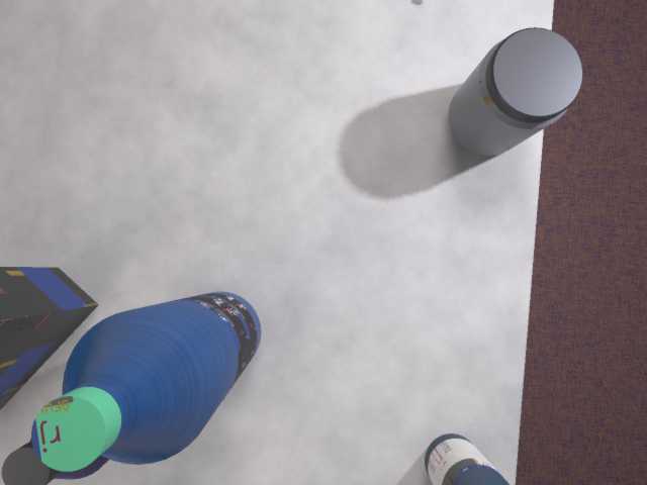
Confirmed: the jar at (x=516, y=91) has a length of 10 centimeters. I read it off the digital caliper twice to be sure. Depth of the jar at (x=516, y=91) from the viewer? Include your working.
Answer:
True span ≈ 10.0 cm (your figure)
Edge pixels: (463, 145), (567, 41)
Span in pixels = √((567 − 463)² + (145 − 41)²) = 147 px
Focal length ≈ 470 px
Distance = focal length × true span / span in pixels = 470 × 10.0 / 147 = 32.0 cm
